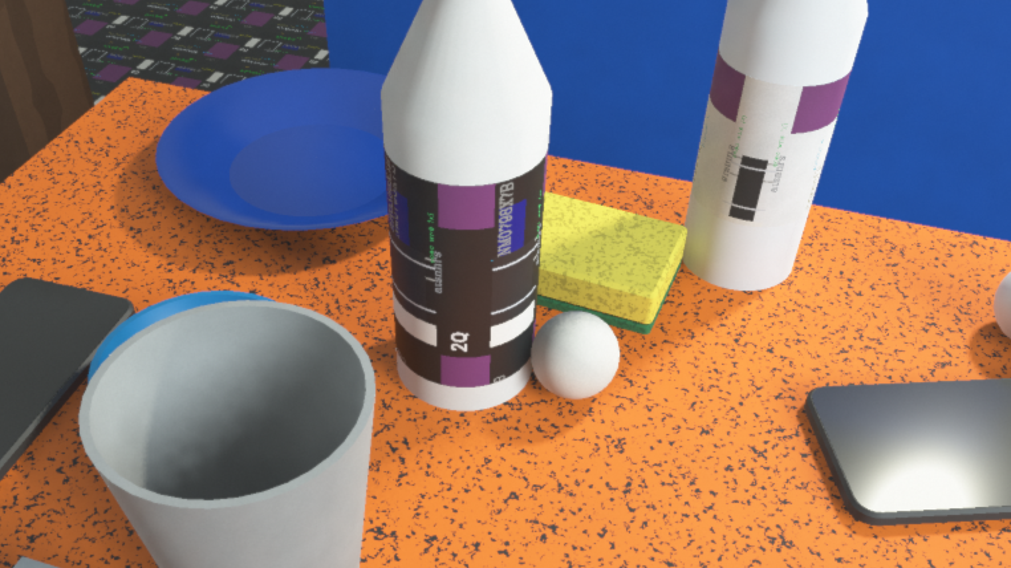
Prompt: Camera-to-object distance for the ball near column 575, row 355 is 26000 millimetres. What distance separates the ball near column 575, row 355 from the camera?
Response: That 26000 millimetres doesn't fit this picture. I'd estimate 430 millimetres.

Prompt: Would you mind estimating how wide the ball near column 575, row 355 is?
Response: 38 millimetres.

